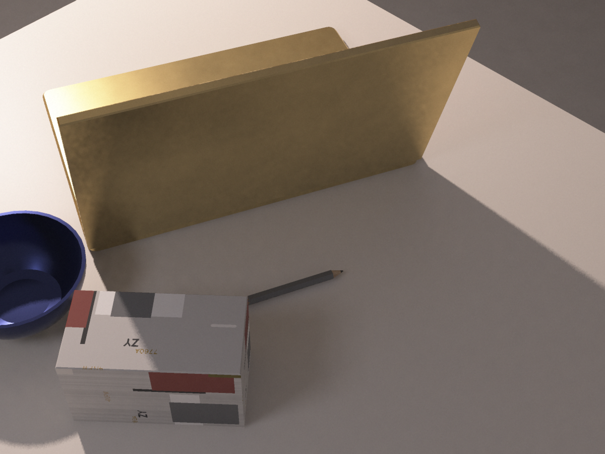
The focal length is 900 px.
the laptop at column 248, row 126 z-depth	68 centimeters.
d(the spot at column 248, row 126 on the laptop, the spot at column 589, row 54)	173 centimeters.
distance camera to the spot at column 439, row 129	89 centimeters.
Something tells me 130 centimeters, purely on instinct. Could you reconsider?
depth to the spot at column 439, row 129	89 centimeters.
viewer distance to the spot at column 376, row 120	75 centimeters.
